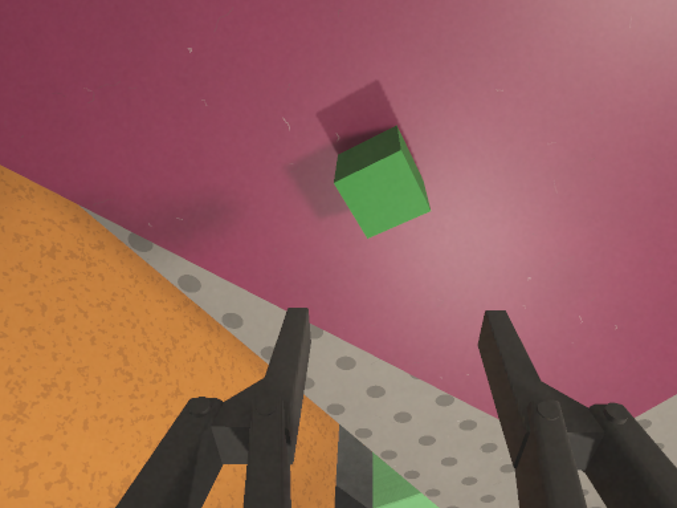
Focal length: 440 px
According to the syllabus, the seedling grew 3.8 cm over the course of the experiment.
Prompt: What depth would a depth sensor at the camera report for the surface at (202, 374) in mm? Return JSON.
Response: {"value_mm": 747}

